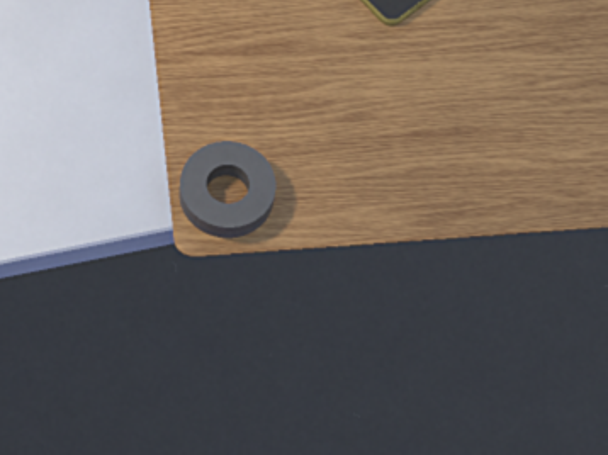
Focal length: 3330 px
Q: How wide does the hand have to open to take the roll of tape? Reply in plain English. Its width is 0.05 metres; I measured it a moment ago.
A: The span of the roll of tape from edge to edge is 0.05 metres.
